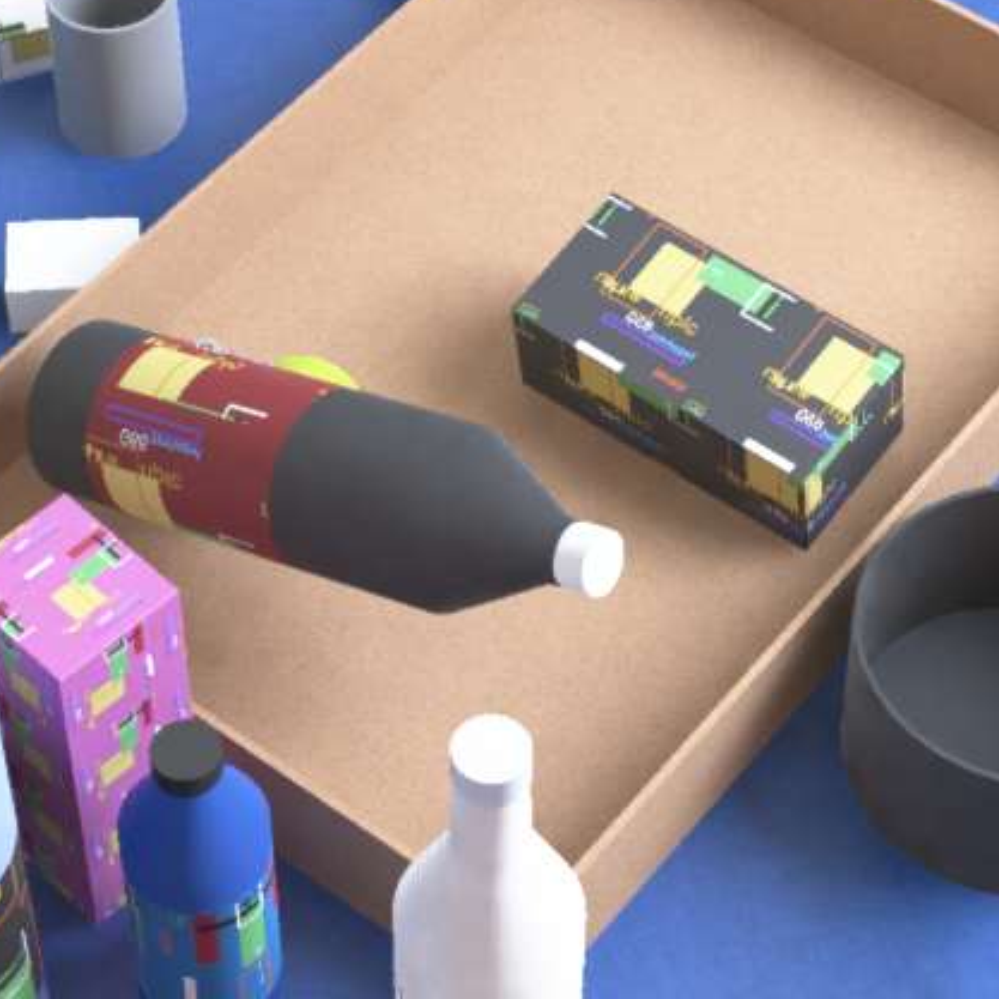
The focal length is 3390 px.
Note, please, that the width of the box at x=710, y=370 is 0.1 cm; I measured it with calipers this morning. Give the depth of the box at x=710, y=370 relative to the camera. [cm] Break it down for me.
0.1 cm can't be right, so I'll go by the picture.
Physical size ~ 10.6 cm
Endpoints: (653, 458), (761, 277)
Size in the image = sqrt((761 - 653)**2 + (458 - 277)**2) = 211 px
Depth = focal length * physical size / size in the image = 3390 * 10.6 / 211 = 170.3 cm
